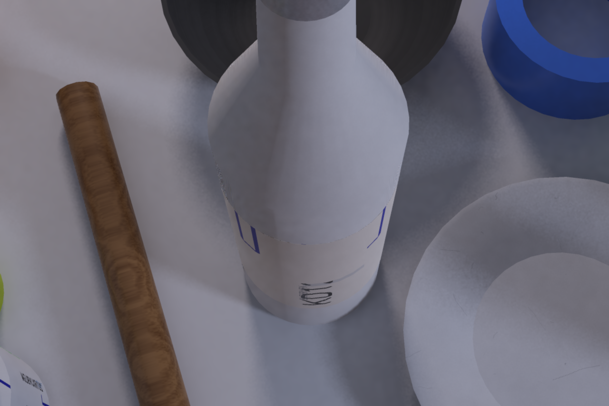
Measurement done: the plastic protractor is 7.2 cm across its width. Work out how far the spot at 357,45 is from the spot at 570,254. around 26.3 cm
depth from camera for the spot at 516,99 around 56.7 cm
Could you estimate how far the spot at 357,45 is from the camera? around 31.7 cm
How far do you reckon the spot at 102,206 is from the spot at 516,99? around 24.8 cm
